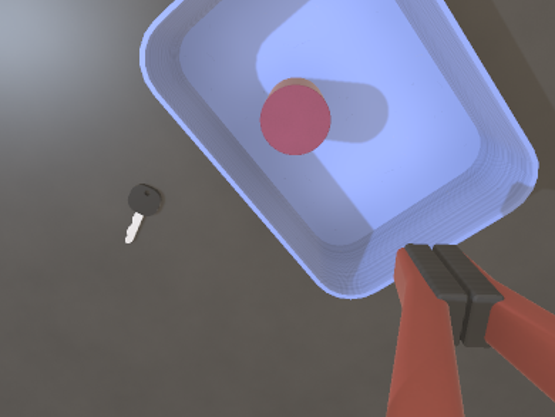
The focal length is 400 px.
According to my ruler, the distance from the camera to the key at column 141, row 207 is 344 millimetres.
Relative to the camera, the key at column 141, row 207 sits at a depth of 344 millimetres.
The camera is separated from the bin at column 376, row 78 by 295 millimetres.
